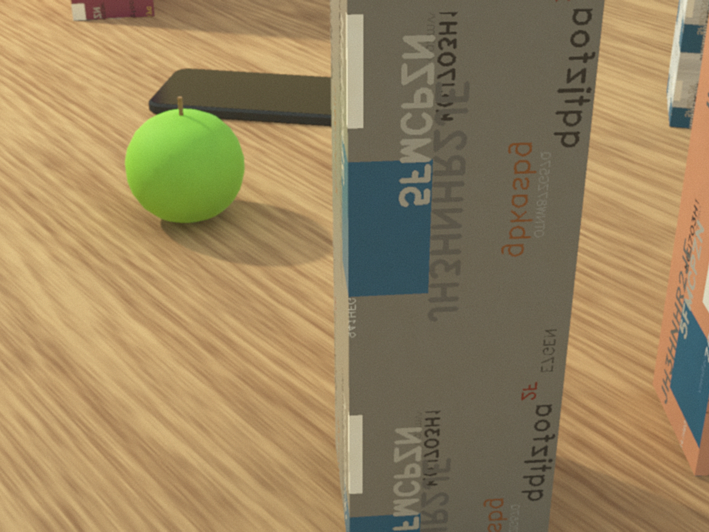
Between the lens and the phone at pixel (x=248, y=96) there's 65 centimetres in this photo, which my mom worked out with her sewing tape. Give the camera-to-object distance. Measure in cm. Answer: 65 centimetres
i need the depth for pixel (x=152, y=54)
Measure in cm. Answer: 73.2 centimetres
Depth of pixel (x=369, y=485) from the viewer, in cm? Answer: 32.4 centimetres
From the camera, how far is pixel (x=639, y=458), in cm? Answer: 38.1 centimetres
